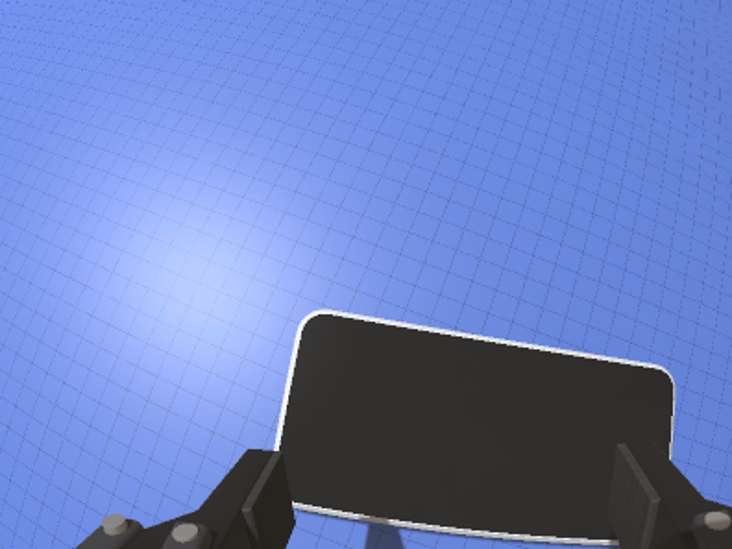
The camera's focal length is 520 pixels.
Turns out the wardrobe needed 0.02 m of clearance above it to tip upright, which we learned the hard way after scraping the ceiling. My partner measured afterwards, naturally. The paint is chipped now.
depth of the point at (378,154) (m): 0.211
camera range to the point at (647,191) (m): 0.205
